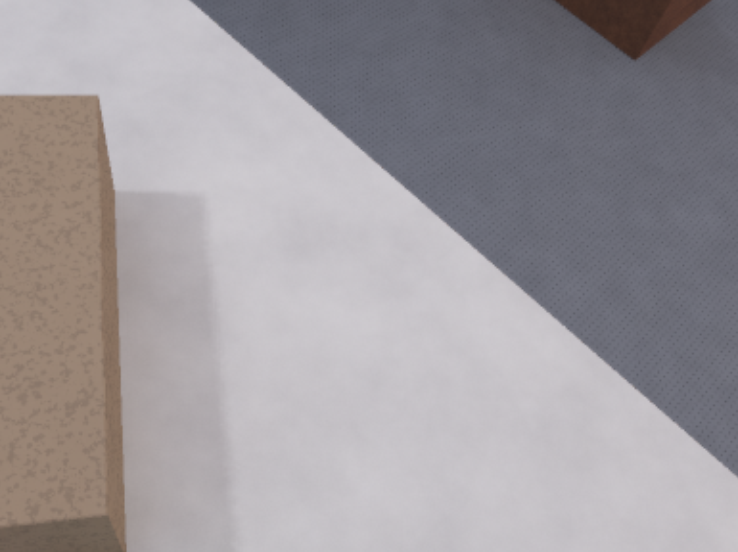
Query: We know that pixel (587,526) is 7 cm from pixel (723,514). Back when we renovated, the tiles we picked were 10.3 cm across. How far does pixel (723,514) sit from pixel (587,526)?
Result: Straight line: 7 cm.
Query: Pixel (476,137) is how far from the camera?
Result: That's 122.9 cm.
